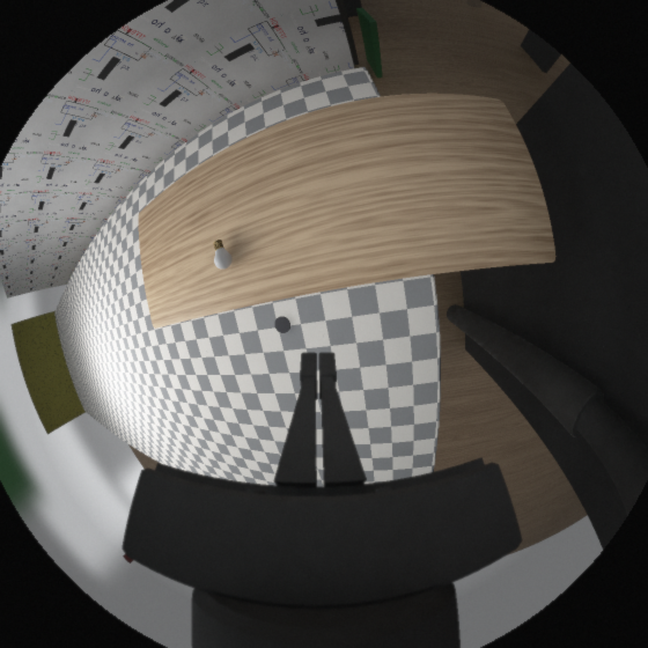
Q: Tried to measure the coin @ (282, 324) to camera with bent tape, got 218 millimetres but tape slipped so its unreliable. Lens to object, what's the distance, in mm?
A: 253 millimetres
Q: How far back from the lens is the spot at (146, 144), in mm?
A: 303 millimetres
